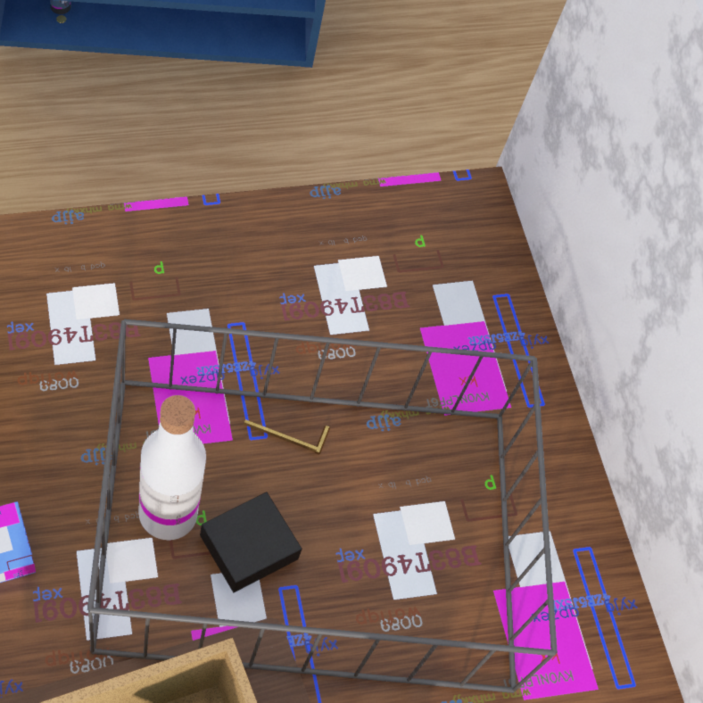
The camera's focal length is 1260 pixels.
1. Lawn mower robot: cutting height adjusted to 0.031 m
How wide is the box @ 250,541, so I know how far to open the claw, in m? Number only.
0.081
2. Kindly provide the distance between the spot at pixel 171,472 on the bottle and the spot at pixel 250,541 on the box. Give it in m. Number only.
0.148
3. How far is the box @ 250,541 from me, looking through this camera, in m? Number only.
1.231
